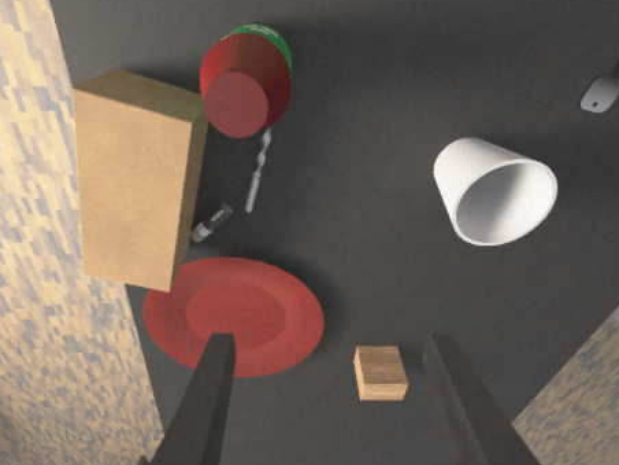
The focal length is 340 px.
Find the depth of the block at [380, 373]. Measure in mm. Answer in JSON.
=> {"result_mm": 449}
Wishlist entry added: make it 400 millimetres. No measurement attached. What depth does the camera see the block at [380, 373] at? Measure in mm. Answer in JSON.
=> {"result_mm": 449}
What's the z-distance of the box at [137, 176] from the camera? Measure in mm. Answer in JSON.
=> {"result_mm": 247}
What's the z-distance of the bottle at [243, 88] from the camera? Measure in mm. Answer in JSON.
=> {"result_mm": 155}
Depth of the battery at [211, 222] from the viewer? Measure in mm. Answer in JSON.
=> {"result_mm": 338}
